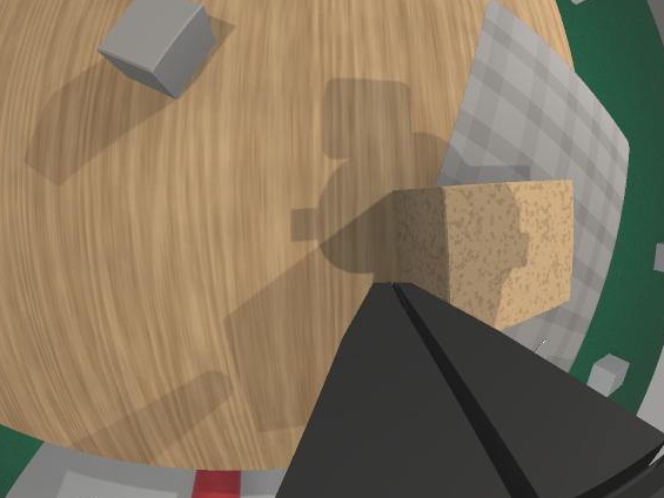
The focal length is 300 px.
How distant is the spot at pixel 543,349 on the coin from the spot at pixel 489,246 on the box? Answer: 18.8 centimetres
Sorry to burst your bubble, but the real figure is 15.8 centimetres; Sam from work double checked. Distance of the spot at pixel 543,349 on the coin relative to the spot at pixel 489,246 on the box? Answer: 15.8 centimetres
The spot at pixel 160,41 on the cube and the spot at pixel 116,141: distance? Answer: 5.9 centimetres
